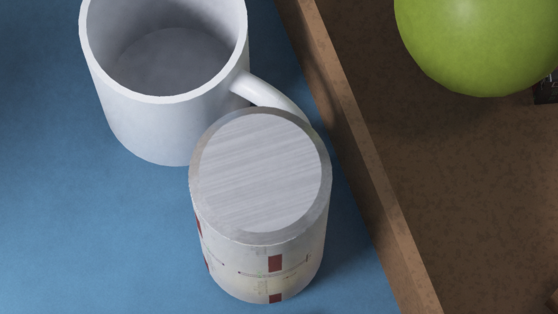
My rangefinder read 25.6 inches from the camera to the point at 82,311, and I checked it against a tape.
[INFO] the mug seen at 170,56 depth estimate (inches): 26.4
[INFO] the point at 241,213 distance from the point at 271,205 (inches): 0.4
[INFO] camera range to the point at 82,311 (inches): 25.6
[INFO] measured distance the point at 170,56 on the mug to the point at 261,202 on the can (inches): 5.6
